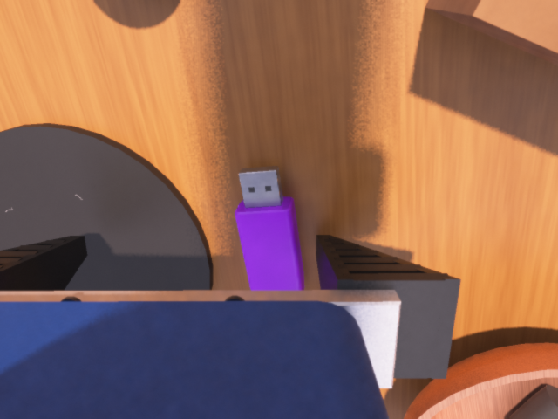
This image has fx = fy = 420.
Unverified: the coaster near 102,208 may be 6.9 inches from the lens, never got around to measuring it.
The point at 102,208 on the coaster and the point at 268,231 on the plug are 2.4 inches apart.
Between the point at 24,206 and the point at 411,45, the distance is 5.5 inches.
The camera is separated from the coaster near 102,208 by 5.8 inches.
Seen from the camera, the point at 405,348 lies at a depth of 3.9 inches.
